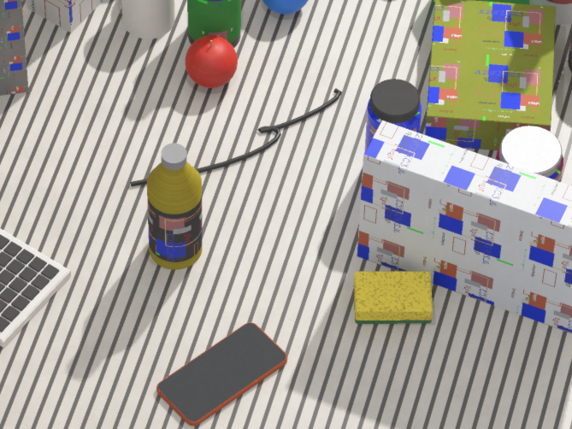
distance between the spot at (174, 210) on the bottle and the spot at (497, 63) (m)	0.5
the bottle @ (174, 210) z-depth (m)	3.5
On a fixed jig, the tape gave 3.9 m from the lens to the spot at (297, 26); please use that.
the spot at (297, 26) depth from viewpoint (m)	3.9
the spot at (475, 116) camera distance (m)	3.7
